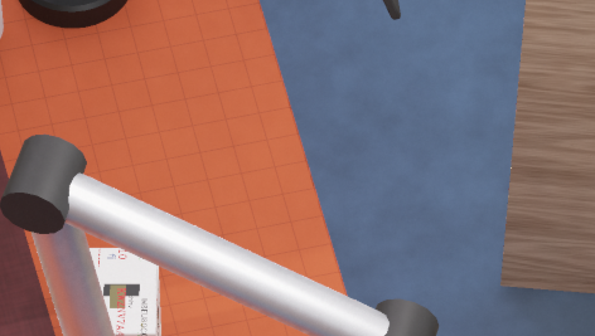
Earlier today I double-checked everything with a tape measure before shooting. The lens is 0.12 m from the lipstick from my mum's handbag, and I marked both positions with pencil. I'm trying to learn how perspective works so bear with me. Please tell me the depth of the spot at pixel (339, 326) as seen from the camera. 3 m
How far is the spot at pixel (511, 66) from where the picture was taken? 4.6 m
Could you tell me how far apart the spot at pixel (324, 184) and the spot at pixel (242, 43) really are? 0.8 m
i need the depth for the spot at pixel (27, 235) 3.6 m
